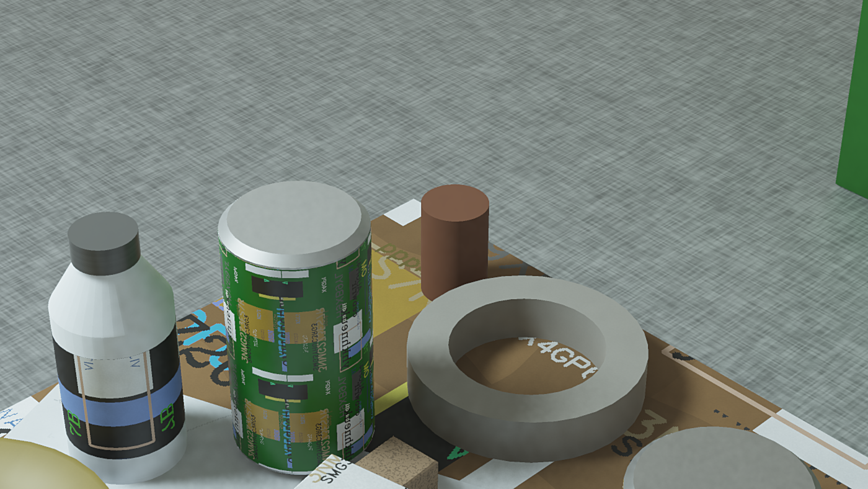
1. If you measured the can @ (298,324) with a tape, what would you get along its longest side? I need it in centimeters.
13.3 cm
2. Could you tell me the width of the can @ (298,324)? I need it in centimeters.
6.5 cm
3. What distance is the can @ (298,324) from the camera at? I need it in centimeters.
78 cm
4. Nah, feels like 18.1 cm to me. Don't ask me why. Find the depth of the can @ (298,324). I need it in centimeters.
78 cm
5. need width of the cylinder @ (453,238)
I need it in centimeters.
3.4 cm
